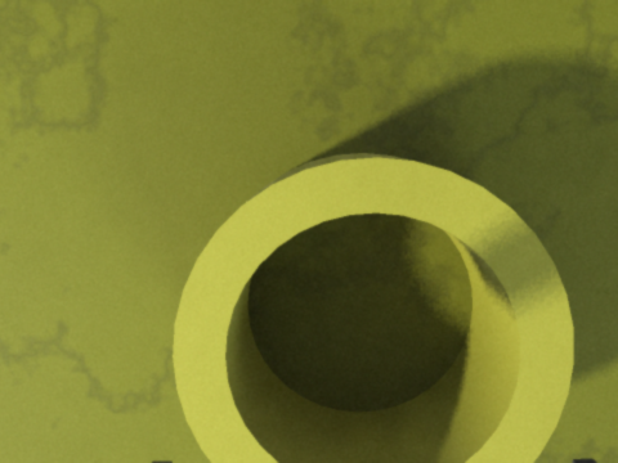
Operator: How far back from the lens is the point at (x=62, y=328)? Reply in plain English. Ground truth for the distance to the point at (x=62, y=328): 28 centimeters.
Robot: The depth is 28 centimeters.
